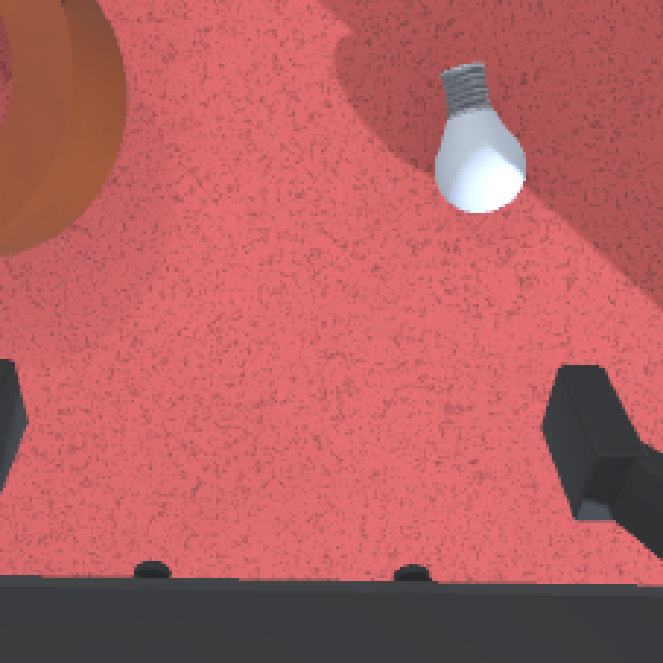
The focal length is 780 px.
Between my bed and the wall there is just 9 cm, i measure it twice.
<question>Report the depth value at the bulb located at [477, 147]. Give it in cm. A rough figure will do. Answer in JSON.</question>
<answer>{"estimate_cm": 23}</answer>
